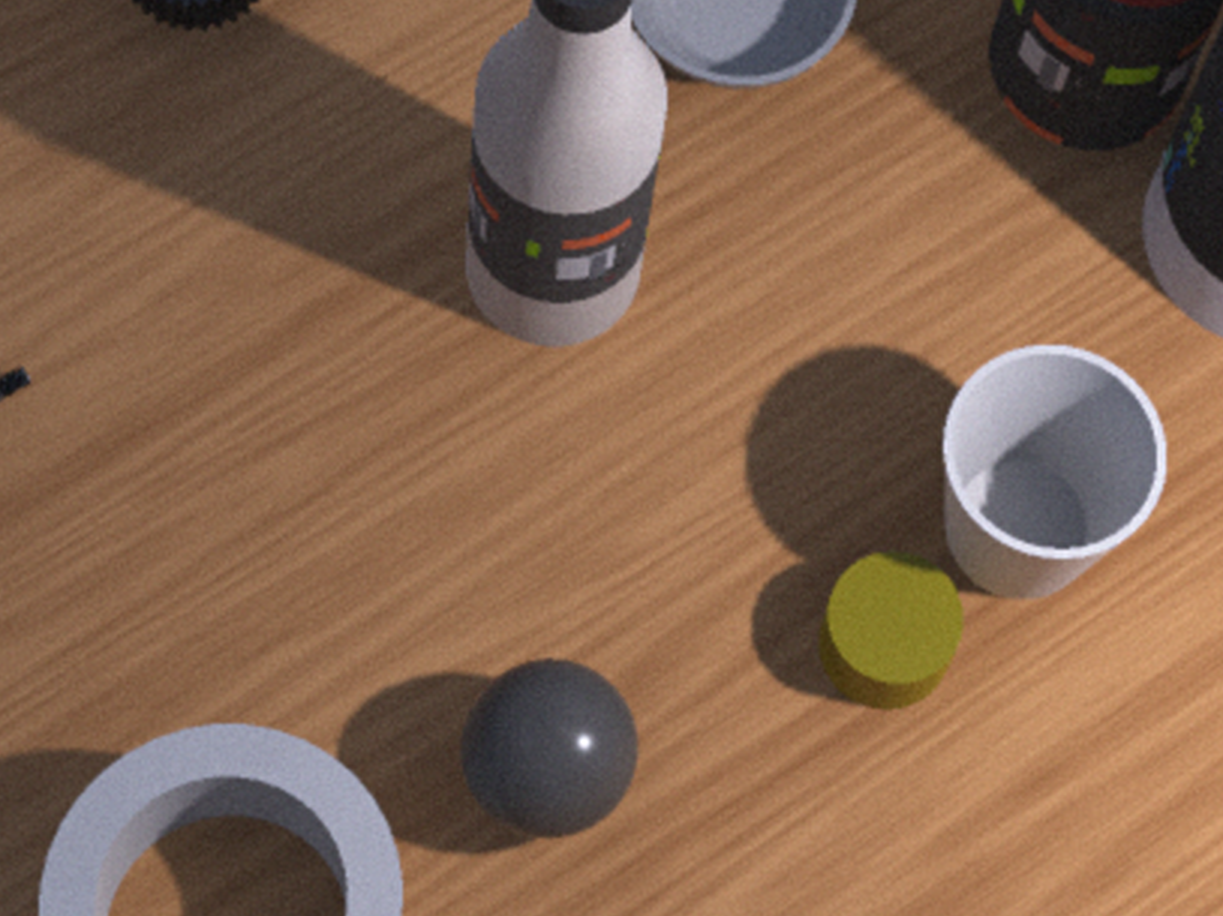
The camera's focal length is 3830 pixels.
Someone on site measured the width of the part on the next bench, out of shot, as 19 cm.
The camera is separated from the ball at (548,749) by 119 cm.
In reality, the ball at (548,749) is 5 cm wide.
